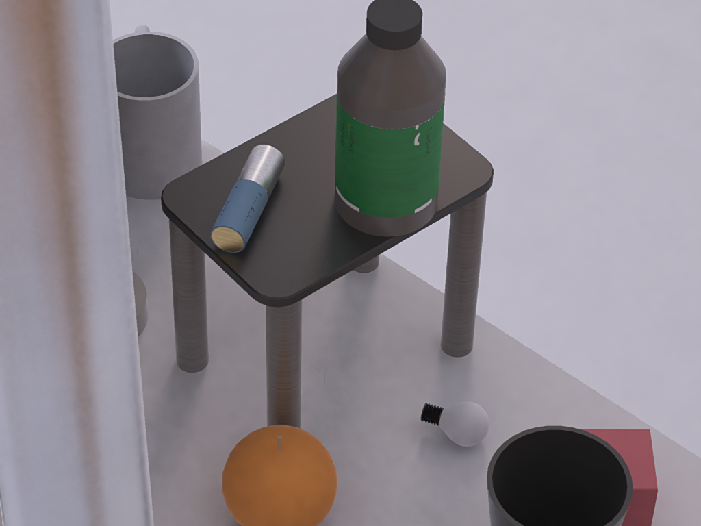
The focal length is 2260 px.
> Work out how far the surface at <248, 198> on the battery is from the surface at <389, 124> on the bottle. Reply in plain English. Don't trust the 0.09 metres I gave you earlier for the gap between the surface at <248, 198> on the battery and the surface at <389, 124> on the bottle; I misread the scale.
Roughly 0.1 metres in a straight line.
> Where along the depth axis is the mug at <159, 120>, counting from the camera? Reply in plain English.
I'd estimate 1.47 metres.
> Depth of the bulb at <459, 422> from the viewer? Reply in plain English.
The camera is 1.36 metres from the bulb at <459, 422>.
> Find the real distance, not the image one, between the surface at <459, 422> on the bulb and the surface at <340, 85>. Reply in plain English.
0.24 metres or so.
